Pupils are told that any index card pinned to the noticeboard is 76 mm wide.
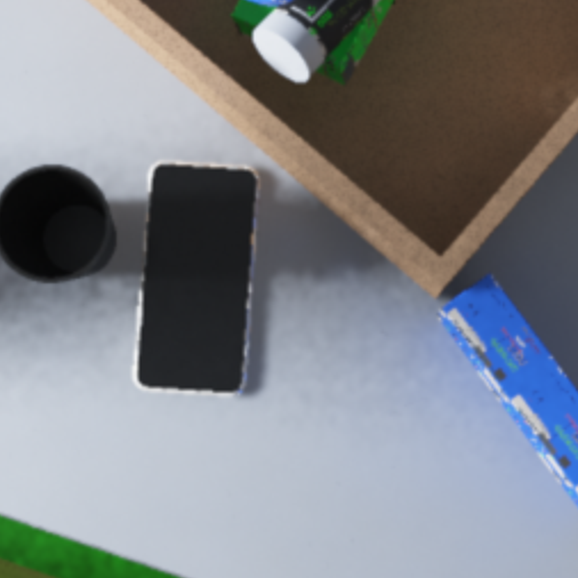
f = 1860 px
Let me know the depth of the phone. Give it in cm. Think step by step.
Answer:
Actual span ≈ 15.3 cm
Edges: (188, 391), (205, 163)
Apparent span = √((205 - 188)² + (391 - 163)²) = 229 px
Distance from the camera = focal length × actual span / apparent span = 1860 × 15.3 / 229 = 124.3 cm
